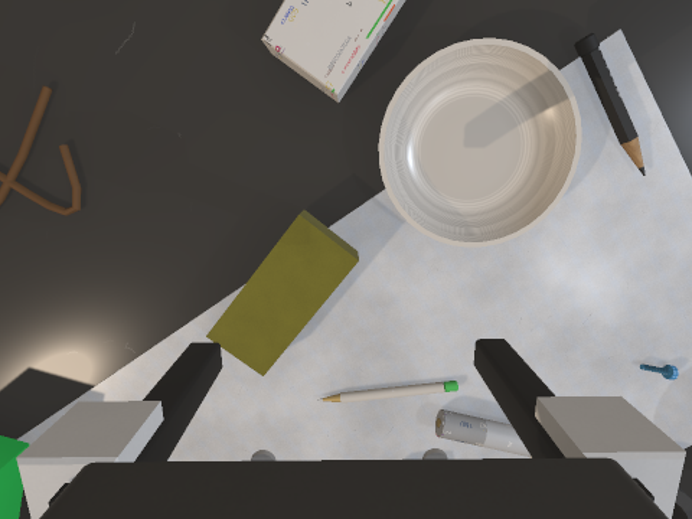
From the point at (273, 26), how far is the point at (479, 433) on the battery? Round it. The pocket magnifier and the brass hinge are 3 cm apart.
I'd say 27 cm.
